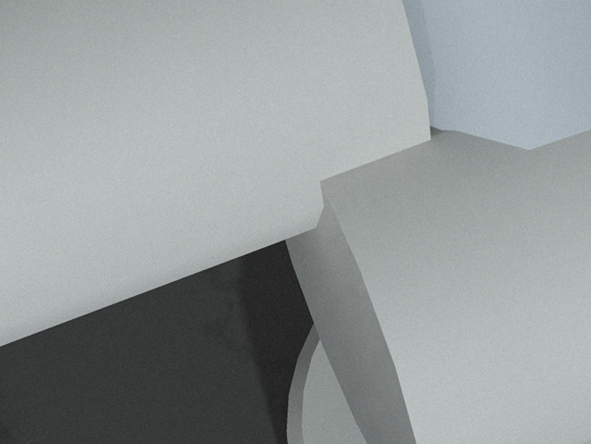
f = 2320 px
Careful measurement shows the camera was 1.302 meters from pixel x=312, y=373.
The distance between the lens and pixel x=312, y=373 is 1.302 meters.
